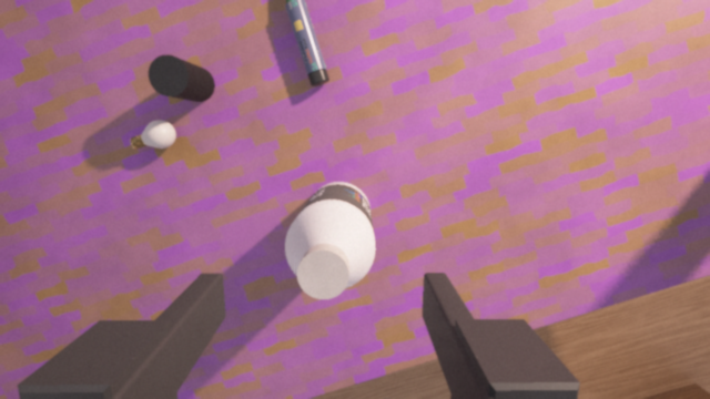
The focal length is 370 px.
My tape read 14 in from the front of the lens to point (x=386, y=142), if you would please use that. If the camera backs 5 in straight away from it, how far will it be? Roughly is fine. 19 in
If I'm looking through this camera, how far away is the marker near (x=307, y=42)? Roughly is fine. about 13 in
